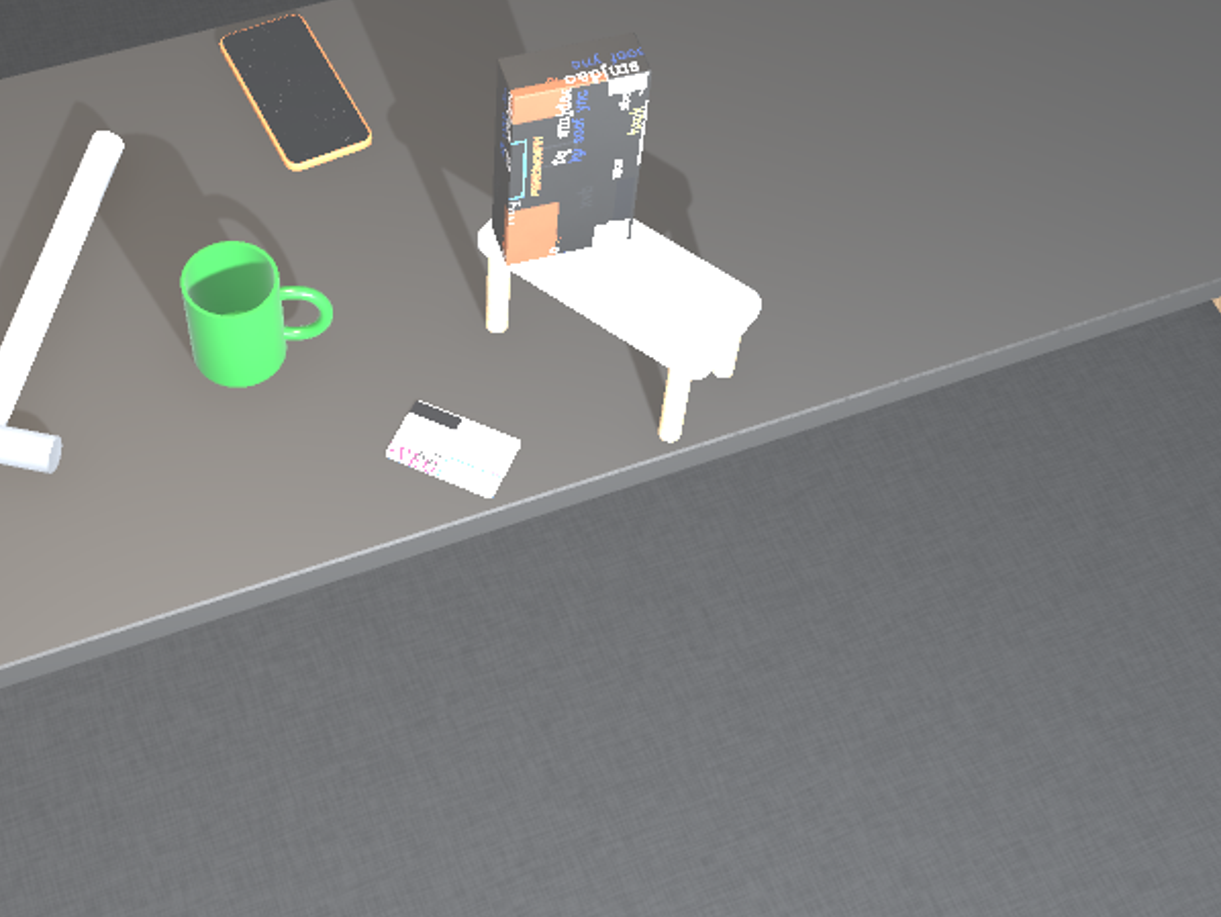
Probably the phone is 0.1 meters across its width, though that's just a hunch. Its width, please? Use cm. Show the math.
Depth ≈ 164.8 cm
Opposite edges: (256, 113), (333, 70)
Size in pixels = √((333 - 256)² + (113 - 70)²) = 88 px
Focal length ≈ 2020 px
True size = depth × size in pixels / focal length = 164.8 × 88 / 2020 = 7.2 cm
